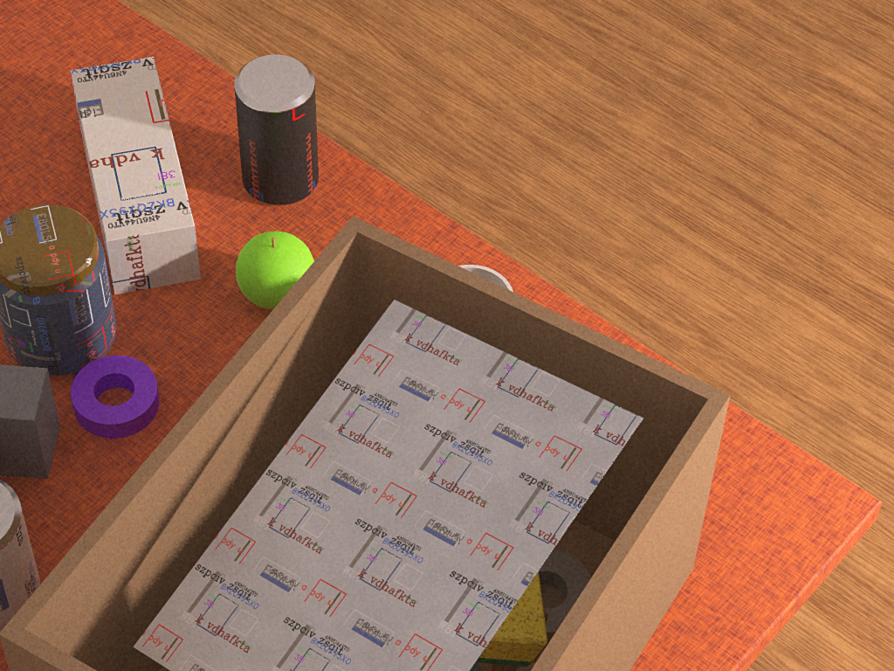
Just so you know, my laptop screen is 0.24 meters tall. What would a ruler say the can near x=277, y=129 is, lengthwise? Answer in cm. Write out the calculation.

Depth ≈ 174.3 cm
Edges: (273, 55), (280, 204)
Apparent size = √((280 - 273)² + (204 - 55)²) = 149 px
Focal length ≈ 2080 px
Actual size = depth × apparent size / focal length = 174.3 × 149 / 2080 = 12.5 cm
